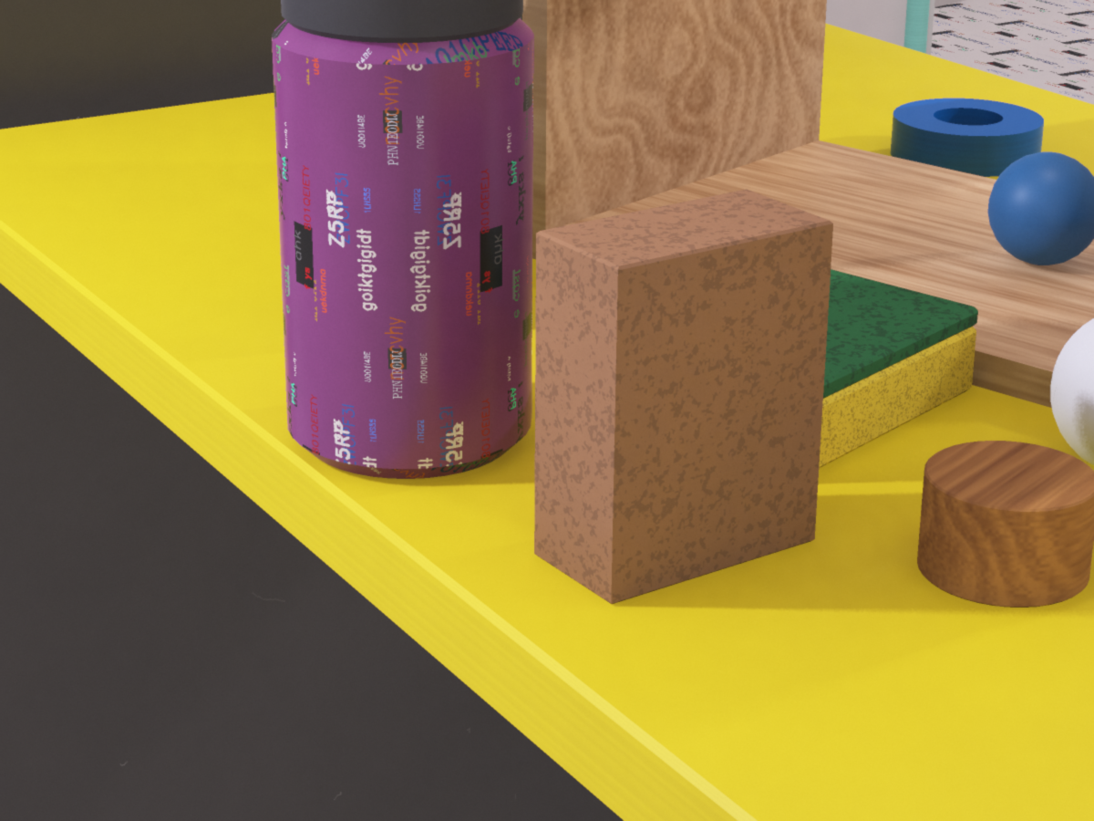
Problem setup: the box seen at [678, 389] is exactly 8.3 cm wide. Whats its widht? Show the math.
Physical size ≈ 8.3 cm (your figure)
So the width is 8.3 cm.
